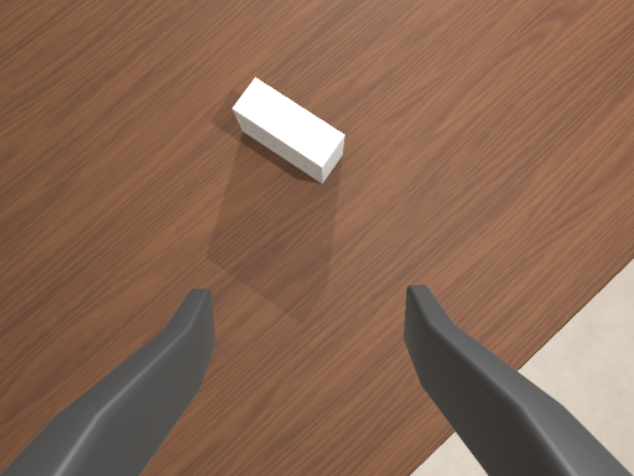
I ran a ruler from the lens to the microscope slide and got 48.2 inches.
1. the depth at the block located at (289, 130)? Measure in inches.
The block located at (289, 130) is at a depth of 16.8 inches.
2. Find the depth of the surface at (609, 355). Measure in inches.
The distance from the camera to the surface at (609, 355) is 47.2 inches.
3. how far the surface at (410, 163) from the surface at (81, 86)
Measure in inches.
Between the surface at (410, 163) and the surface at (81, 86), the distance is 14.3 inches.
